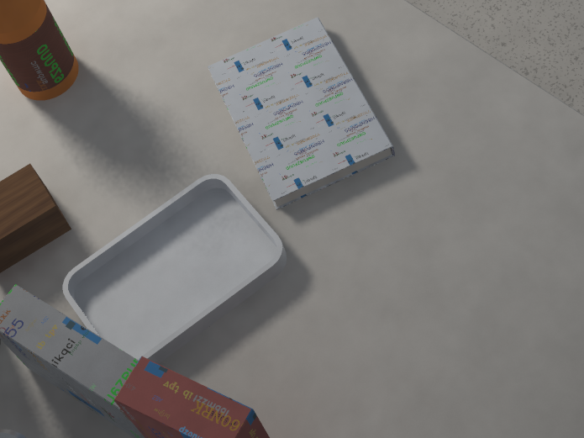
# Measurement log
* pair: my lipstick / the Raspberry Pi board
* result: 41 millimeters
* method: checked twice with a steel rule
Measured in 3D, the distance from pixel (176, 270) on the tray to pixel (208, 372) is 104 millimeters.
